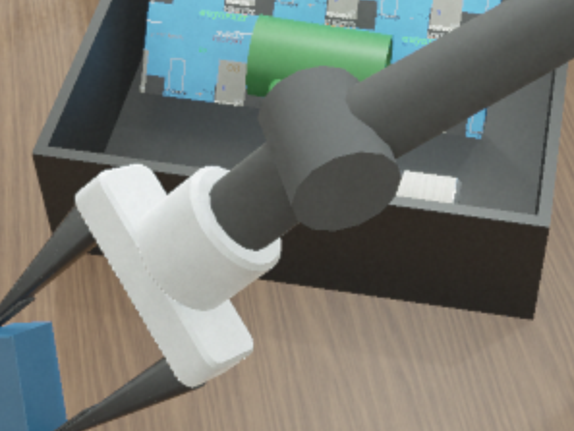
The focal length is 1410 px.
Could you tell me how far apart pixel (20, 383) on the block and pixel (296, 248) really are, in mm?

312

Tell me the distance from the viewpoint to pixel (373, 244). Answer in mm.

1094

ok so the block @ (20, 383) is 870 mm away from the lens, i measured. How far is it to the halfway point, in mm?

435

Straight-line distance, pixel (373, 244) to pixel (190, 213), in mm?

354

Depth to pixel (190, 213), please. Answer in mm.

766

